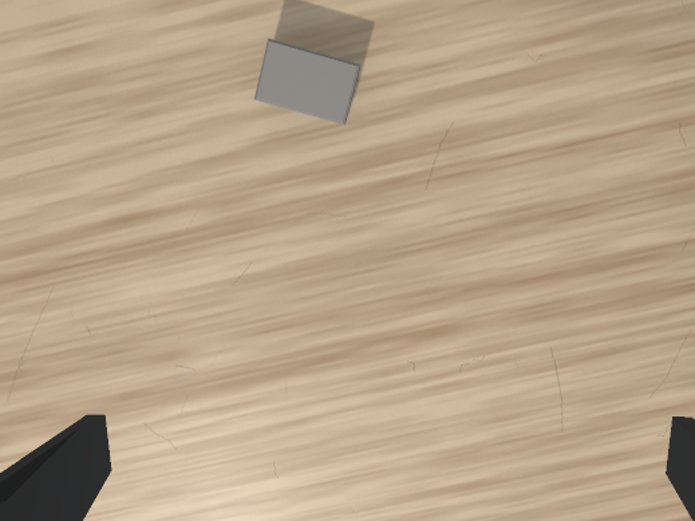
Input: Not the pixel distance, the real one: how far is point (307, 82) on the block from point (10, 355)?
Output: The vector from point (307, 82) on the block to point (10, 355) has a length of 6.9 inches.
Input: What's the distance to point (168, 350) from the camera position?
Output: The depth at point (168, 350) is 12.2 inches.
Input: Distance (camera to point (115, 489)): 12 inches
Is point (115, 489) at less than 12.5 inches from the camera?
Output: yes
